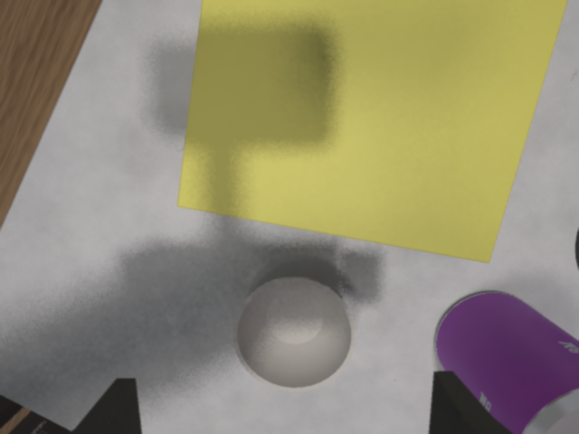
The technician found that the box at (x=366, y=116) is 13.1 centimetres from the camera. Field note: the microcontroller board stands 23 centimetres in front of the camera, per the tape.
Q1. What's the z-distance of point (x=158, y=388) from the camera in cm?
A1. 22.3 centimetres

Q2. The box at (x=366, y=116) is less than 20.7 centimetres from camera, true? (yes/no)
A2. yes

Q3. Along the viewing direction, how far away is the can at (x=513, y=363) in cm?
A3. 14.9 centimetres

